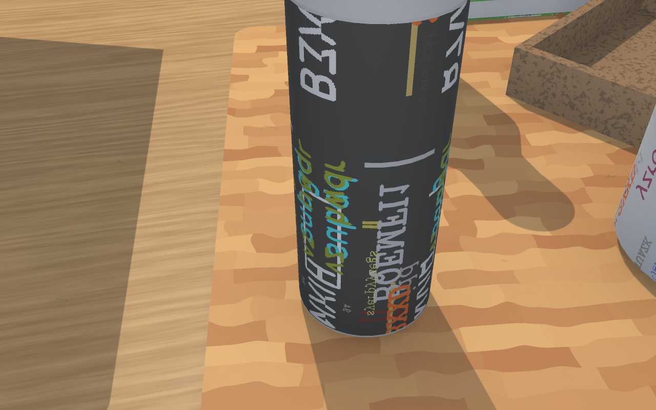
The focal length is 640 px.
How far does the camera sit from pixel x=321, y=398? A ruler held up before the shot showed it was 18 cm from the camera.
That's 18 cm.
